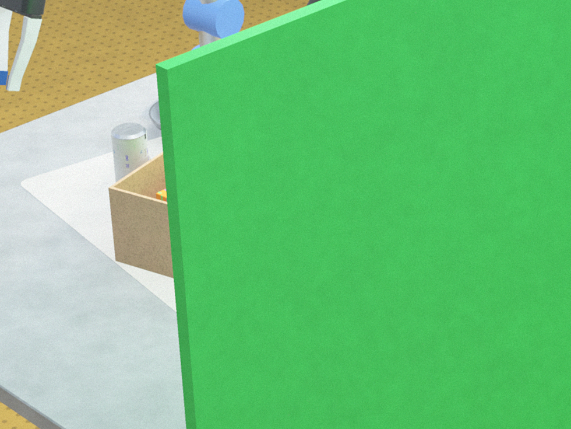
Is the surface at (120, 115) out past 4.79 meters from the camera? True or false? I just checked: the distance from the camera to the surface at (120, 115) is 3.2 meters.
False.

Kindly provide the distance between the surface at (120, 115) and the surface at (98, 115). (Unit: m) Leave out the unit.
0.03

